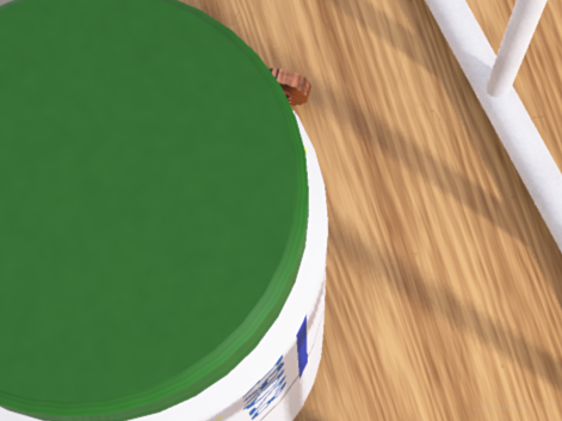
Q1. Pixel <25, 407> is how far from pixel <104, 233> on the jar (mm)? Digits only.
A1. 30

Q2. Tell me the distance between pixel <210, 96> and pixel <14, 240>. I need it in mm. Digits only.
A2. 39

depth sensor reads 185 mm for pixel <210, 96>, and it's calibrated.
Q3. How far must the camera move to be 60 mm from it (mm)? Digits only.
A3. 125

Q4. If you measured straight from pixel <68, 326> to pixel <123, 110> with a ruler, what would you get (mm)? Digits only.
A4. 37

